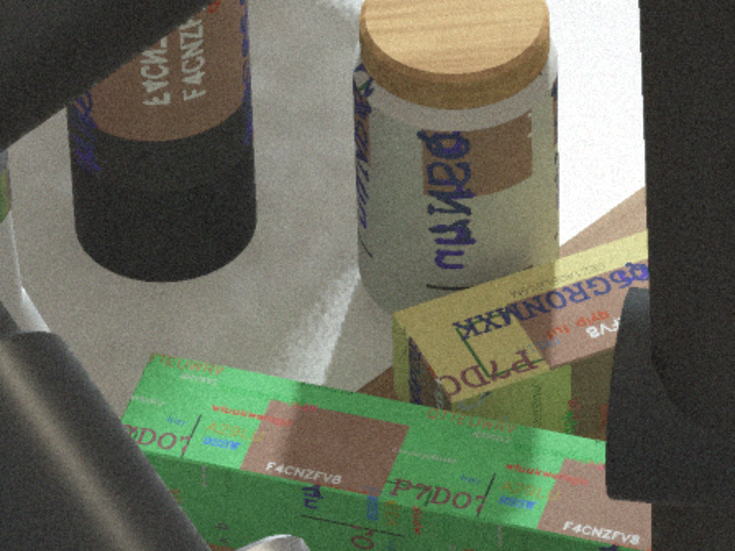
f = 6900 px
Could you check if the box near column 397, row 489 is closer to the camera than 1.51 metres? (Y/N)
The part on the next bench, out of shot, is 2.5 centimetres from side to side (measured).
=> N.
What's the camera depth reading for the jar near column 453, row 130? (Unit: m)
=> 2.15 metres.
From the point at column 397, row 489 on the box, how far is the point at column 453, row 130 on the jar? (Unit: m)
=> 0.12 metres.
